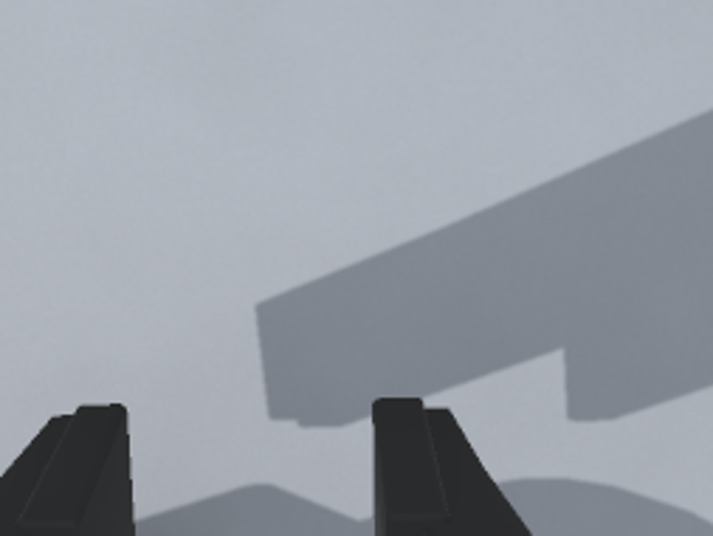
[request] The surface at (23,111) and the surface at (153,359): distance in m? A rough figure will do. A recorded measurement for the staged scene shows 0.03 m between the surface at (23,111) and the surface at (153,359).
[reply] 0.03 m.
